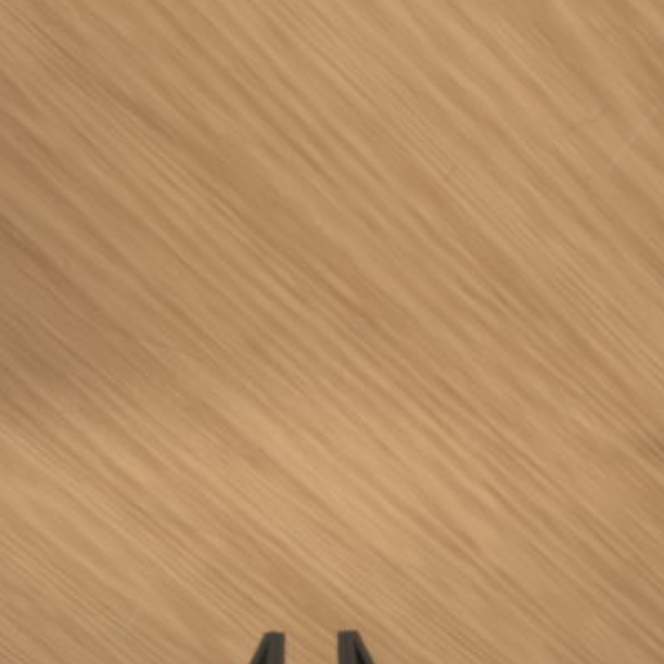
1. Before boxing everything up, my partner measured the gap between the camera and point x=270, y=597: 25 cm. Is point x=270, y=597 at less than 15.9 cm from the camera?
No.
